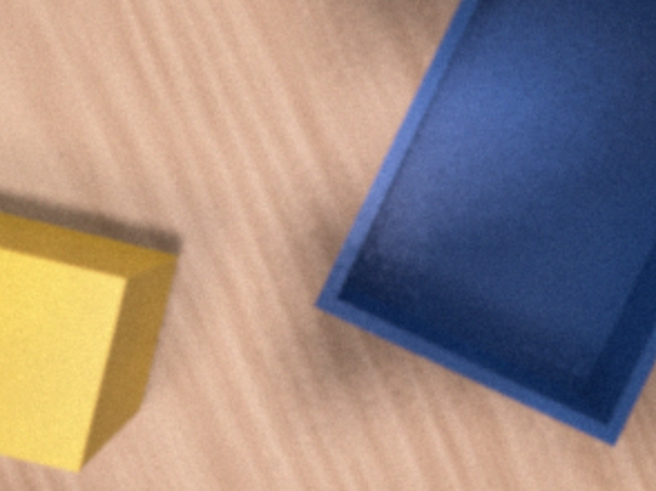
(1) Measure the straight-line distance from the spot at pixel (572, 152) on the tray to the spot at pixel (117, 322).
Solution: Approximately 0.112 m
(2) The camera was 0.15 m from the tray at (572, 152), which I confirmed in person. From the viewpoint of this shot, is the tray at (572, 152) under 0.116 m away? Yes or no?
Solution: No
